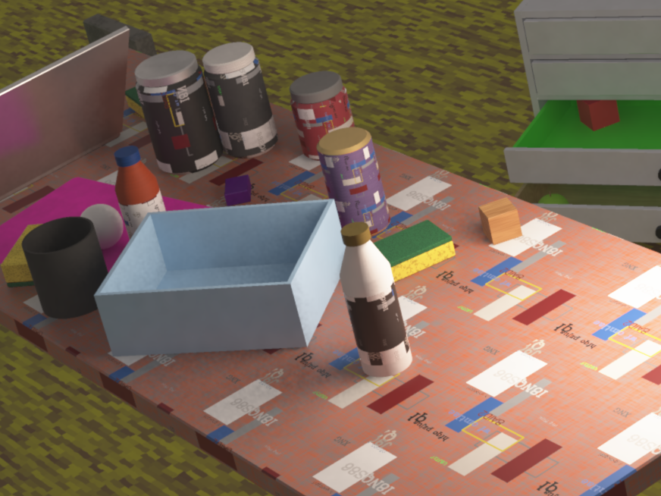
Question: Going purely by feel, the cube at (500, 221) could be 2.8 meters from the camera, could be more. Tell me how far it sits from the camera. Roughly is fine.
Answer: About 2.6 meters.

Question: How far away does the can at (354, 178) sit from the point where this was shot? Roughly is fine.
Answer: About 2.6 meters.

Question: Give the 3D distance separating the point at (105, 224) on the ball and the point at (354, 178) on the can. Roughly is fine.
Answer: About 0.3 meters.

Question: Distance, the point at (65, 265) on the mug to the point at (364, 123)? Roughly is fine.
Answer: About 2.6 meters.

